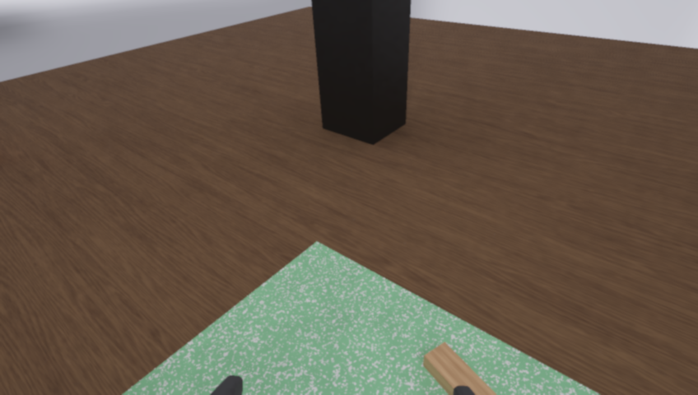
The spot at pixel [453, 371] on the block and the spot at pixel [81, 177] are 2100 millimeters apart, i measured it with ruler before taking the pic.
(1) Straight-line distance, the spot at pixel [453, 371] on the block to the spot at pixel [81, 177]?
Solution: 2100 millimeters
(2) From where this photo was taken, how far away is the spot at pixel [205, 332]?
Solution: 392 millimeters
